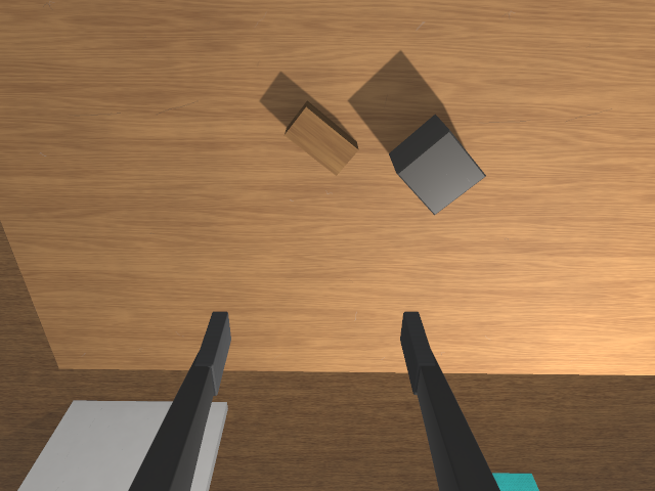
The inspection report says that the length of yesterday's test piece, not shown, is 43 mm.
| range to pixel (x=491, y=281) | 521 mm. |
